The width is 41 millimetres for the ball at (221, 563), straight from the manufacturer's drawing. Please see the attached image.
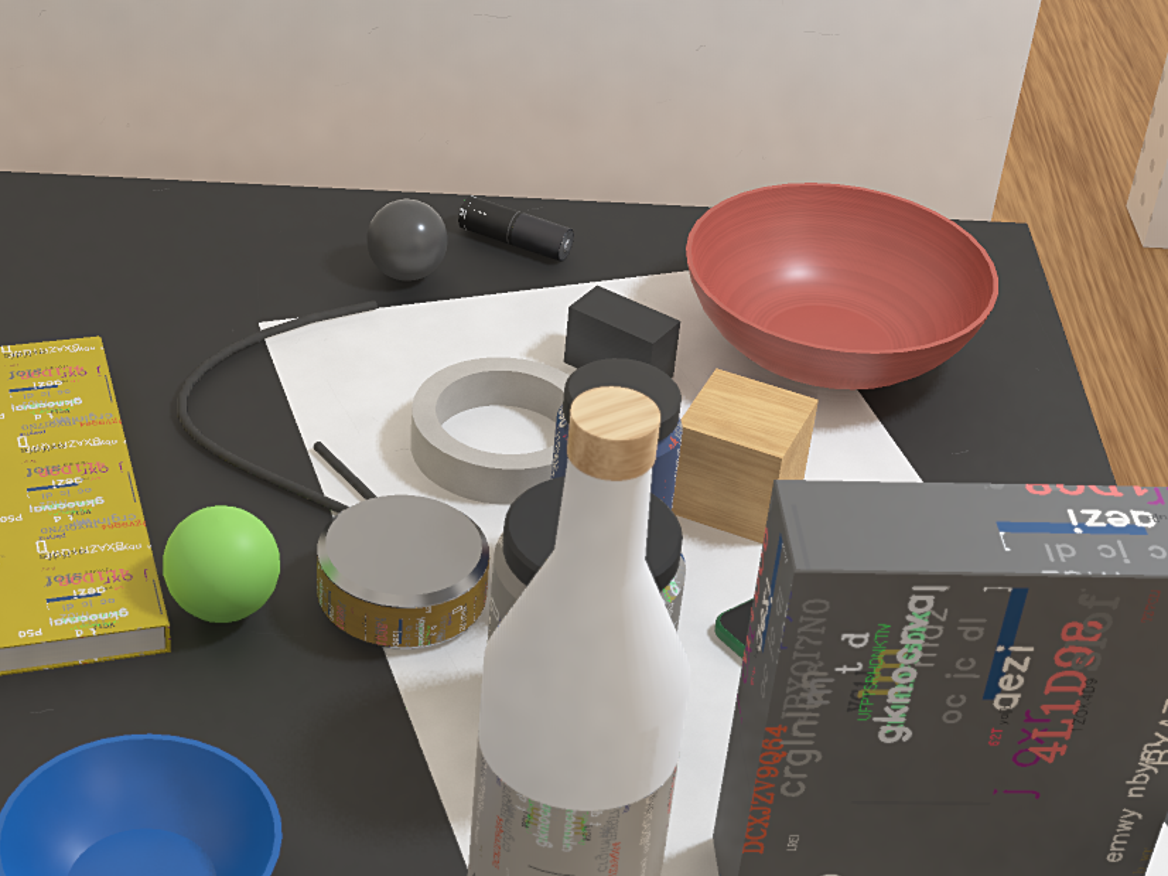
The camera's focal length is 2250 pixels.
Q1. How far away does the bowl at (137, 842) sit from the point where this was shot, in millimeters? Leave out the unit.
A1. 729

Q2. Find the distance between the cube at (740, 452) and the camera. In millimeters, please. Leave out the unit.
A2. 849

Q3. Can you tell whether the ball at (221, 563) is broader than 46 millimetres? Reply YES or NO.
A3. NO

